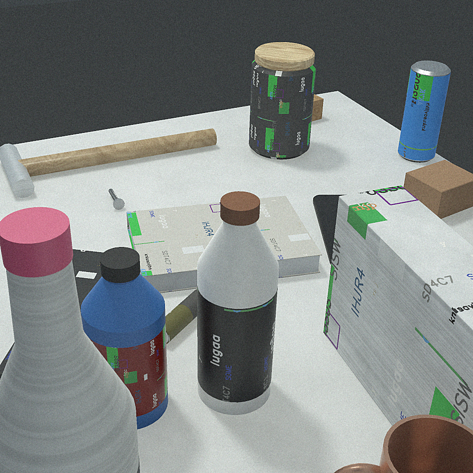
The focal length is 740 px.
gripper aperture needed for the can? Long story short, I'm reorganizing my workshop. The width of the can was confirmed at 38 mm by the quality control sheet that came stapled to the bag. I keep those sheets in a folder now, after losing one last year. 38 mm wide.
